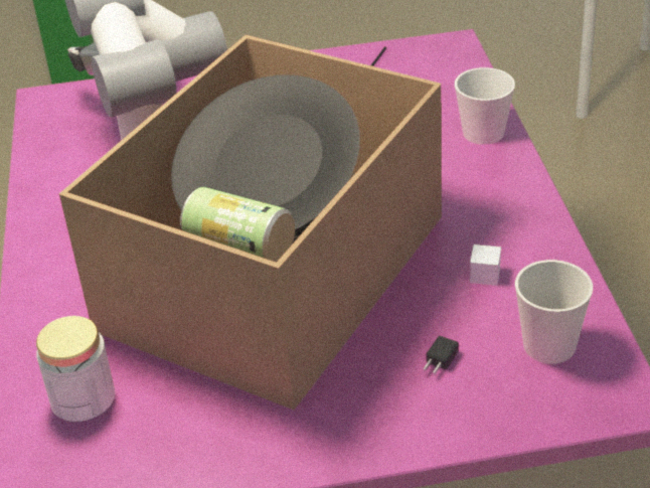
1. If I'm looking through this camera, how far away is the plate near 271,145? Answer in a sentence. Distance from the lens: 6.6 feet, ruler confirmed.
That's 6.6 feet.
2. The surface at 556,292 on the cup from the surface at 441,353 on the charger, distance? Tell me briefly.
Straight line: 0.7 feet.
